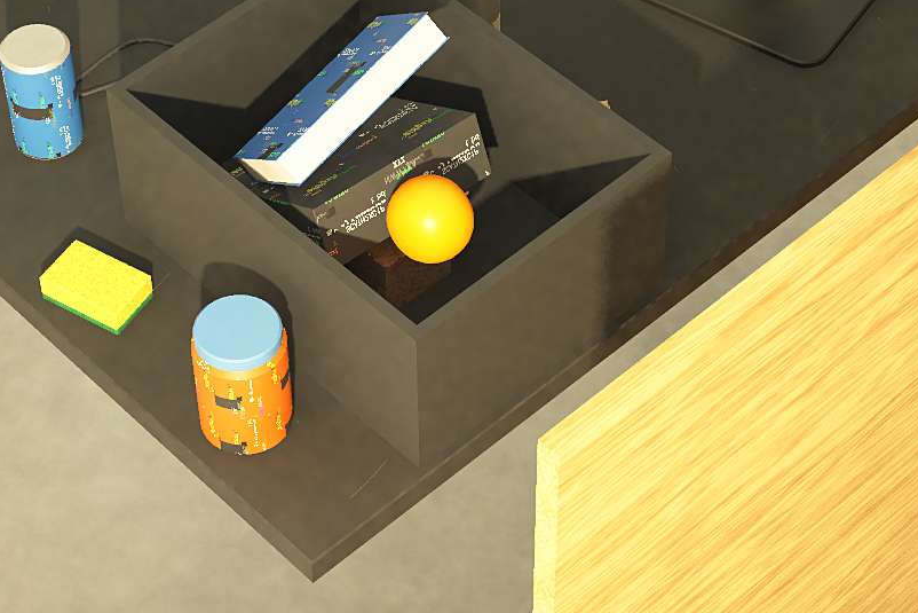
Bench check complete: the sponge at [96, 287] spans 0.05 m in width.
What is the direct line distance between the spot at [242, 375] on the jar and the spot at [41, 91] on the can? It comes to 0.33 m.
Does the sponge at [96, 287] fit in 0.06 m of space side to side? Yes
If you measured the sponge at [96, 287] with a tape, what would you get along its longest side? 0.07 m.
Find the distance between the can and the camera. 1.97 m from the camera.
